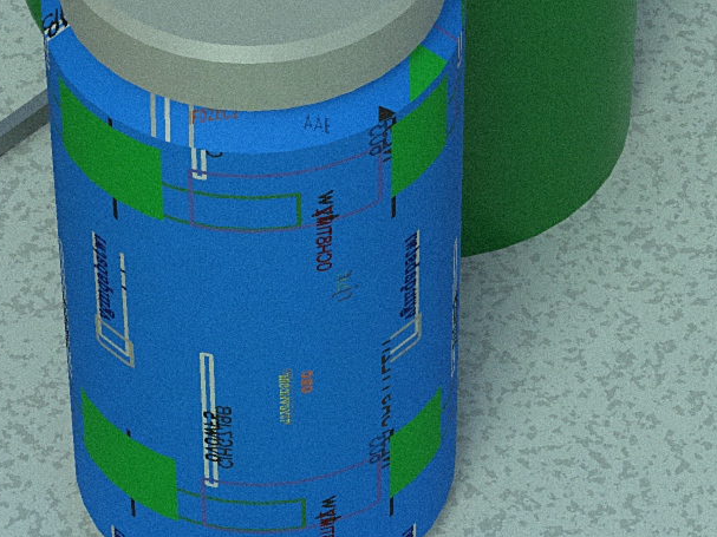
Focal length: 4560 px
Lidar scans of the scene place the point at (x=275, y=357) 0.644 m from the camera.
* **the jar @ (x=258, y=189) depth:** 0.618 m.
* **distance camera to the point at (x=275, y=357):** 0.644 m.
